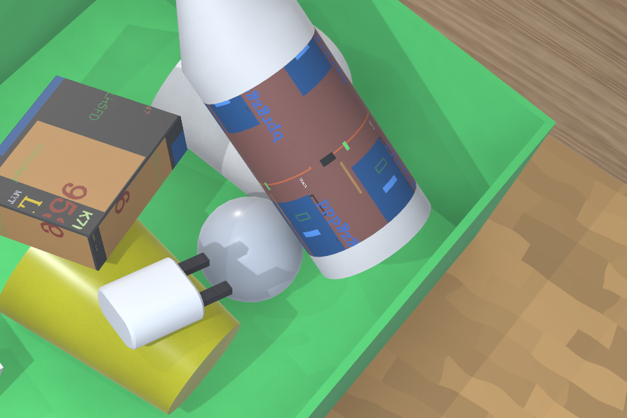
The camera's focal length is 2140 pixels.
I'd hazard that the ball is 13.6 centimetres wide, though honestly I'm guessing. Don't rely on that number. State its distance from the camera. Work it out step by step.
Real size ≈ 5.2 cm
Endpoints: (207, 278), (286, 223)
Apparent size = √((286 - 207)² + (278 - 223)²) = 96 px
Depth = focal length × real size / apparent size = 2140 × 5.2 / 96 = 115.9 cm
